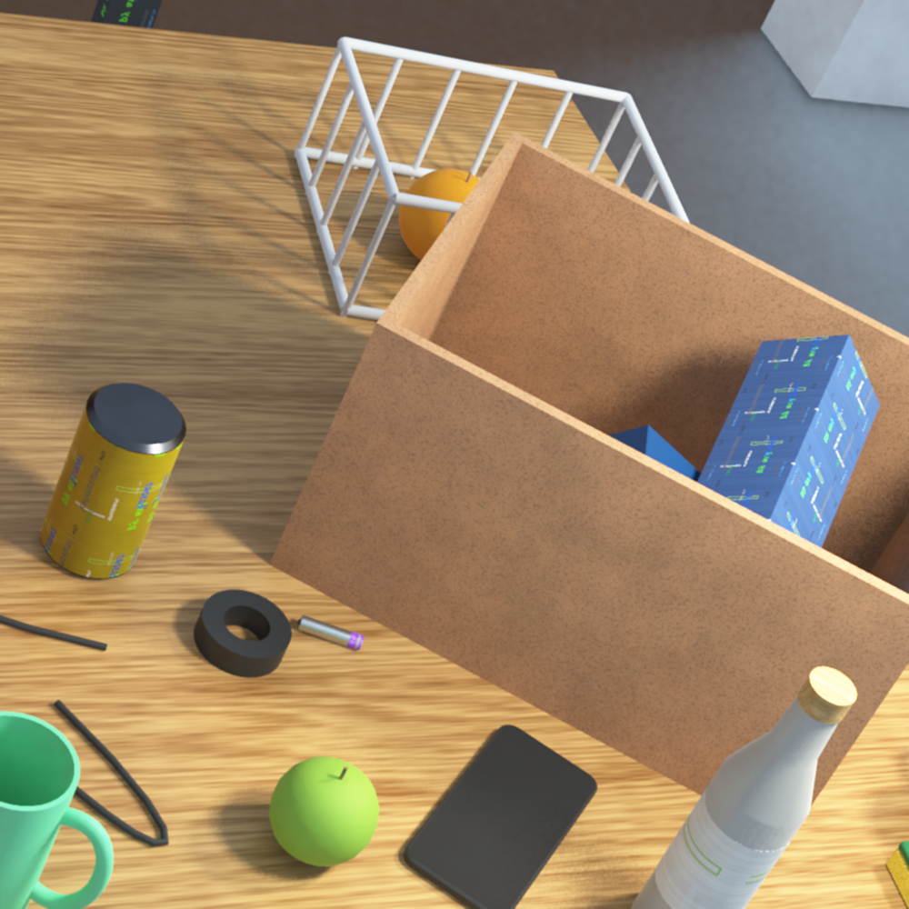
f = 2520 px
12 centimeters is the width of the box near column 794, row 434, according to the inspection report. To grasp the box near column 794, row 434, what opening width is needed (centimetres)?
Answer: 12
